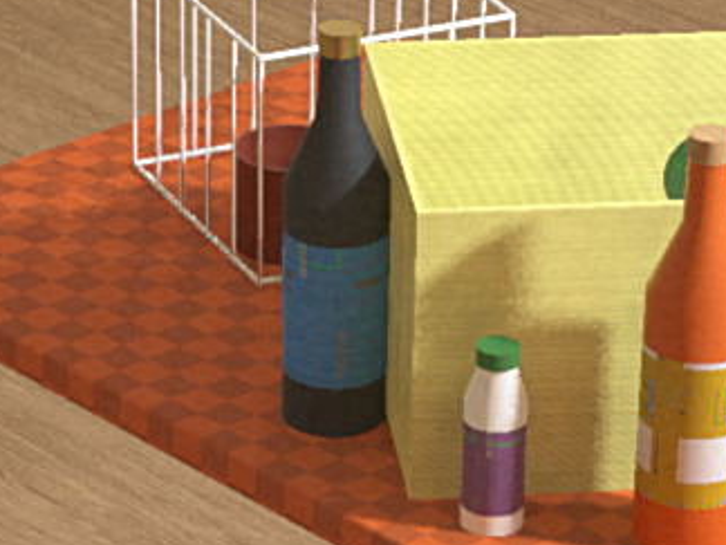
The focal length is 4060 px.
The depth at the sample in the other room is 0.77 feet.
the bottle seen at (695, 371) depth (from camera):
8.9 feet
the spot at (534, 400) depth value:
9.2 feet
